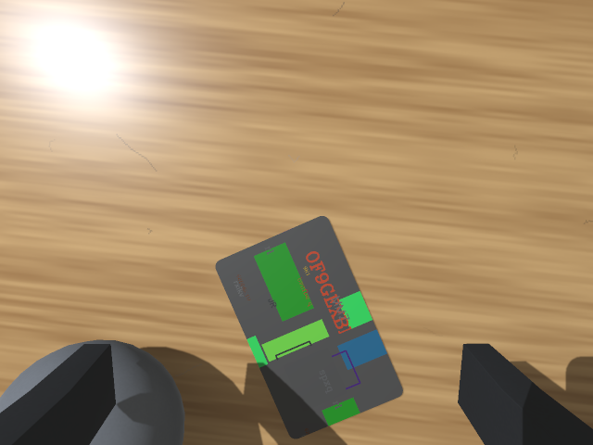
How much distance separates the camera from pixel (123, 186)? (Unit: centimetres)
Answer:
18.6
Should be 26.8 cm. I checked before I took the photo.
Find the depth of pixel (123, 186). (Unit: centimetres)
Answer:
26.8
